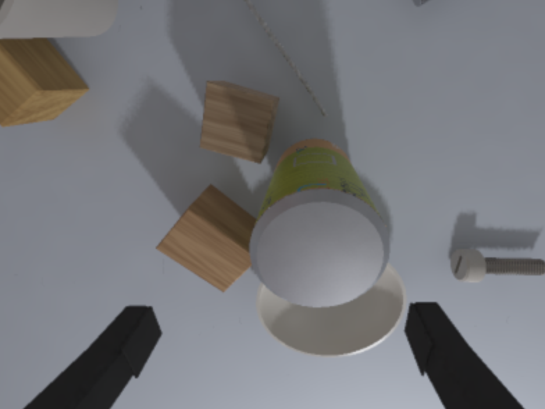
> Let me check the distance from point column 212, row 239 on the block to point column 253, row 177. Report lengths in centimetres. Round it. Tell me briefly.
Around 7 centimeters, point to point.
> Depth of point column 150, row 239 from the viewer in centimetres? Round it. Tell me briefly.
Around 28 centimeters.
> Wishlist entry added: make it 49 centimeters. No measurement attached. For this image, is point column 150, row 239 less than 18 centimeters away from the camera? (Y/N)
N
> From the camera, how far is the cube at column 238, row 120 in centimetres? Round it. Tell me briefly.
Estimated at 18 centimeters.
